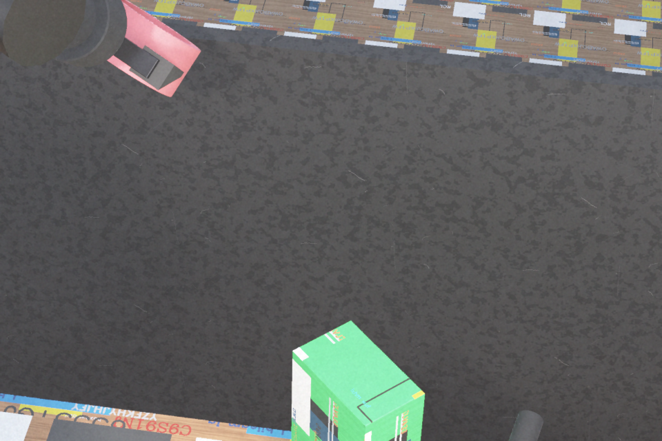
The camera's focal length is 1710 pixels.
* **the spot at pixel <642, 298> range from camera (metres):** 1.78
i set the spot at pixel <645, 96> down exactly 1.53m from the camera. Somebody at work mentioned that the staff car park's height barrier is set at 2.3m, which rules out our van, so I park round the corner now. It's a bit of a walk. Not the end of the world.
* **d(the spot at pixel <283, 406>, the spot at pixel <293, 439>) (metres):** 0.46
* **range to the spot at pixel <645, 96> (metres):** 1.53
